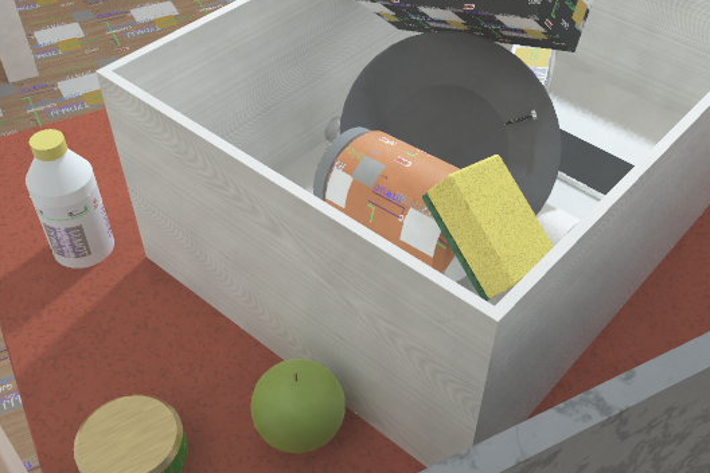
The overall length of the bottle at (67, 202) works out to 6 inches.
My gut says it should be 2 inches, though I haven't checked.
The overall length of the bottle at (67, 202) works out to 6 inches.
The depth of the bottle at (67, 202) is 29 inches.
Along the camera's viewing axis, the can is 25 inches out.
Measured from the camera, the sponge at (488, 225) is 22 inches away.
